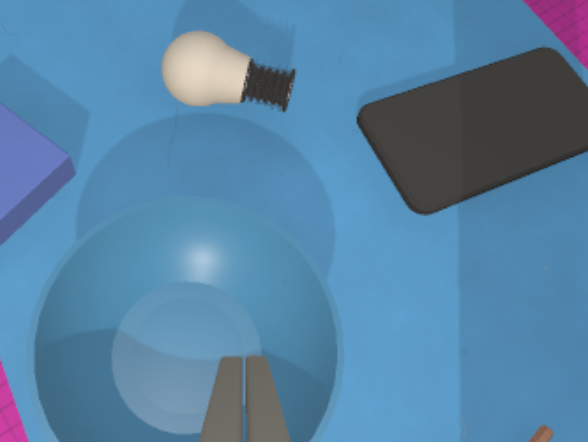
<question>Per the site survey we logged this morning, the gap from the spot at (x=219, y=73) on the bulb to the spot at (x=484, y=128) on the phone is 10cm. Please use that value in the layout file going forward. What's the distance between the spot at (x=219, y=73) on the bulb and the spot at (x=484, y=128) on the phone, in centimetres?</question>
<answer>10</answer>
